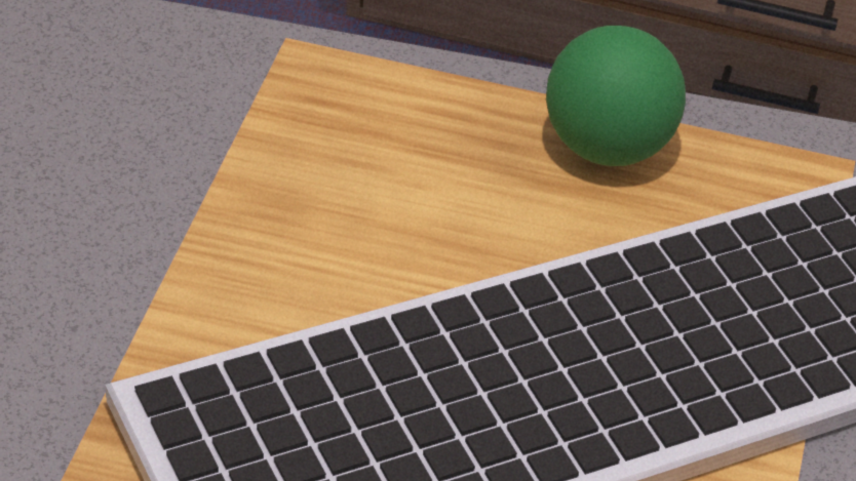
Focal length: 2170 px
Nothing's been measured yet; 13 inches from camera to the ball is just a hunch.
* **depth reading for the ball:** 39.4 inches
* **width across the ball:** 2.6 inches
